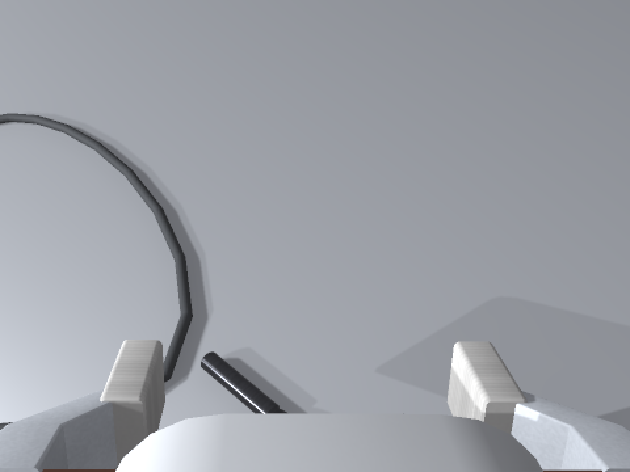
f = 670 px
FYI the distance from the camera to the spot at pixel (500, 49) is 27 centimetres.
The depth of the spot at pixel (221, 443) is 9 centimetres.
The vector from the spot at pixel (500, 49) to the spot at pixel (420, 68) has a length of 3.3 centimetres.
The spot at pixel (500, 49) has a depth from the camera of 27 centimetres.
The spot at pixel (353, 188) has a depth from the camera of 23.1 centimetres.
